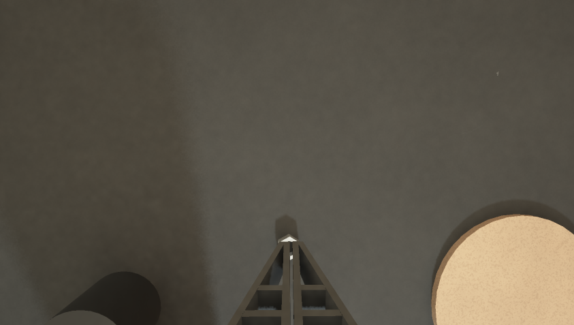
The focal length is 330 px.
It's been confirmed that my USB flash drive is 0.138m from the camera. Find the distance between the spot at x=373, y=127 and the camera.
Approximately 0.157m.
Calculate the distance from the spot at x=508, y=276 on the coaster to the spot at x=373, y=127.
Approximately 0.098m.
